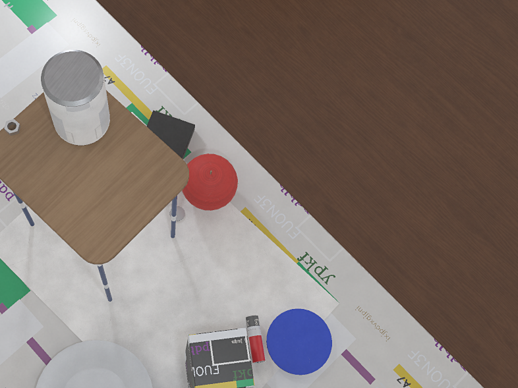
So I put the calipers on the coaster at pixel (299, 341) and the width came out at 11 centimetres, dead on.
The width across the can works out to 7.5 centimetres.
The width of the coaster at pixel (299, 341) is 11 centimetres.
